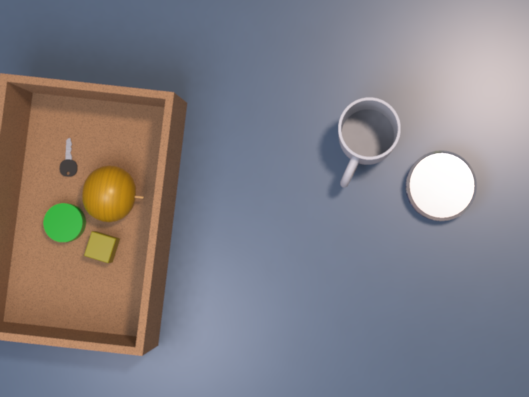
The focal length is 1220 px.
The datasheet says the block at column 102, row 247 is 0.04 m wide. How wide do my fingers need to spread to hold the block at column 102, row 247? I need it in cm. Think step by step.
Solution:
Actual span = 4.0 cm (your figure)
There's nothing to calculate: the width is 4.0 cm.
